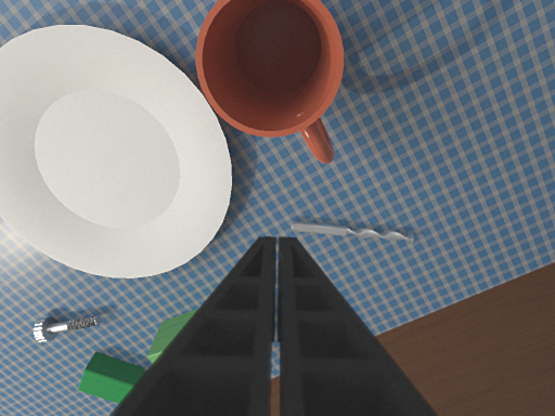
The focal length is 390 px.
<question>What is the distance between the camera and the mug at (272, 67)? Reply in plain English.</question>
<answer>Approximately 0.28 meters.</answer>
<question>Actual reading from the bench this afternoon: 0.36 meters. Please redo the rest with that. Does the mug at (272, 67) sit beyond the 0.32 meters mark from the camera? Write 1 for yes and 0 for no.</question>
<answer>1</answer>
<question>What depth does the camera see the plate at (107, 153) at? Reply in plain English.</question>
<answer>The camera is 0.4 meters from the plate at (107, 153).</answer>
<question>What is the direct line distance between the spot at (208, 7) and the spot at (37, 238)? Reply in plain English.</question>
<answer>I get 0.31 meters.</answer>
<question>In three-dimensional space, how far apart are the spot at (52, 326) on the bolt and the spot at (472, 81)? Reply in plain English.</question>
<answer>It comes to 0.56 meters.</answer>
